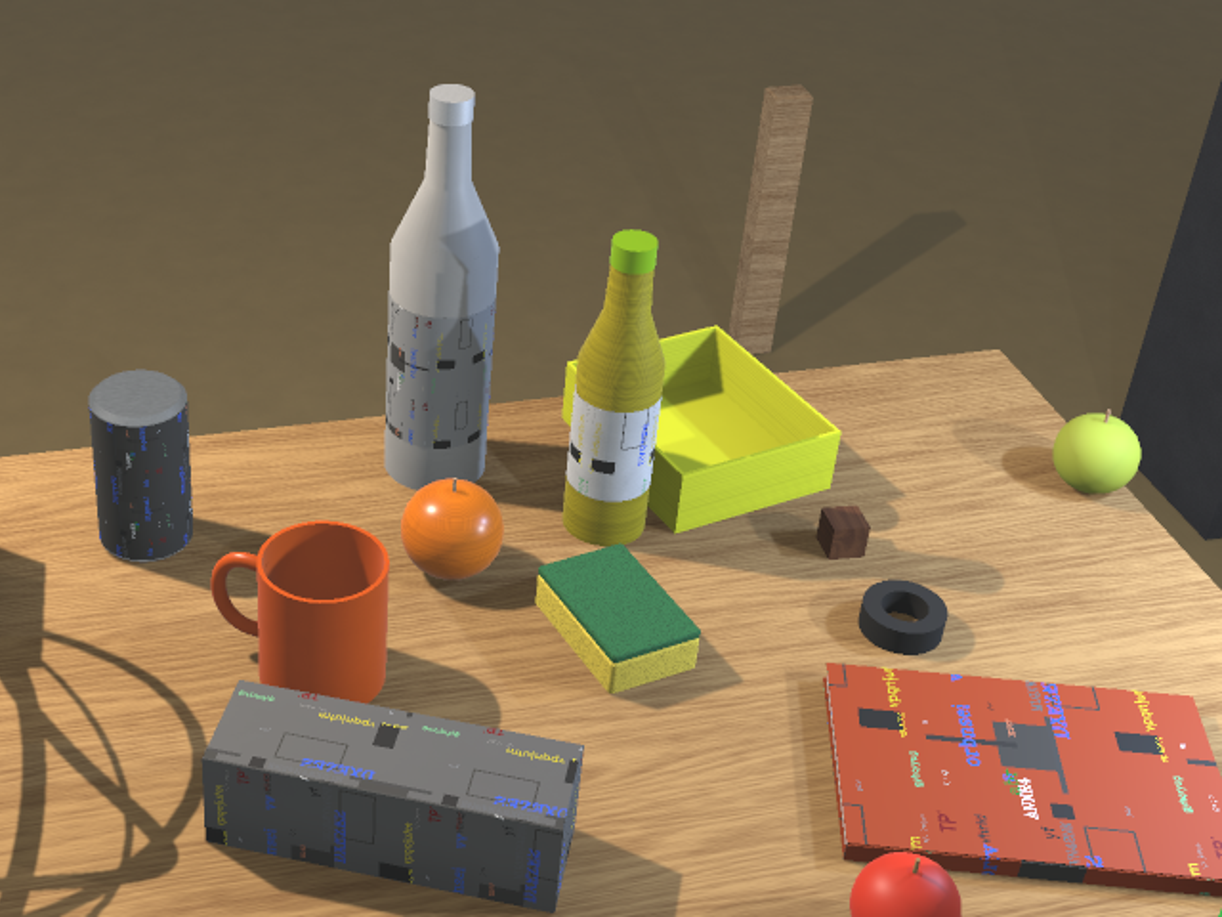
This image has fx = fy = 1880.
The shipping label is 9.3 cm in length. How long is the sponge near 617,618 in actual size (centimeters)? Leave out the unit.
10.7
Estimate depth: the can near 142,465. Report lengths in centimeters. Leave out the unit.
126
